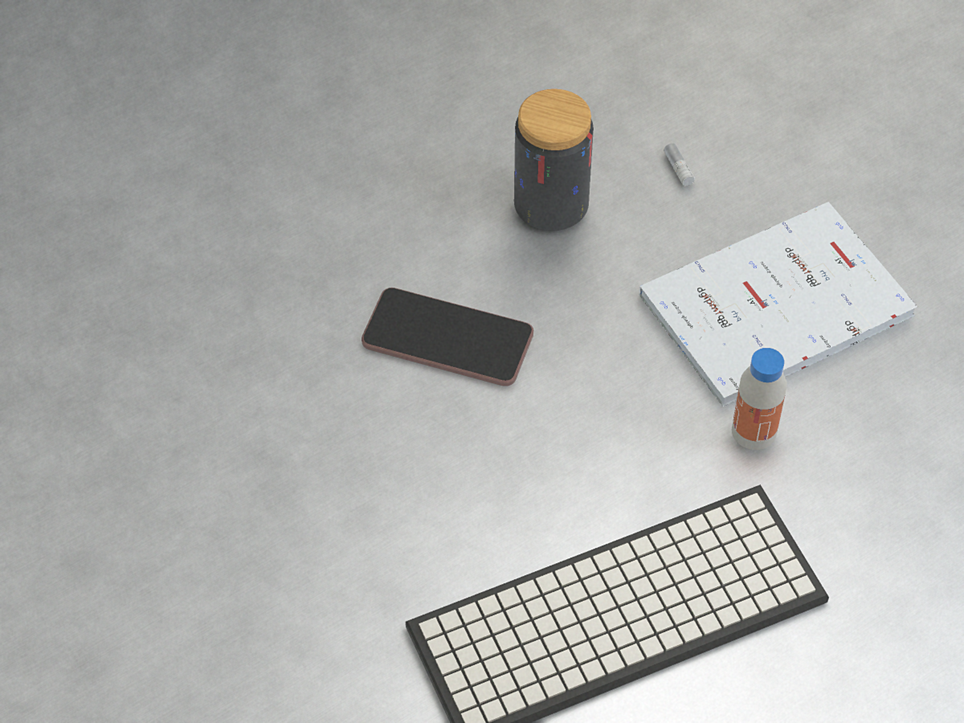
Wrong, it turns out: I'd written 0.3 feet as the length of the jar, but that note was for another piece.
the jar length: 0.5 feet.
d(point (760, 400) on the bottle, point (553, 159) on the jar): 1.1 feet.
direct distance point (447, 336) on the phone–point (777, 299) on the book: 1.1 feet.
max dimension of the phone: 0.5 feet.
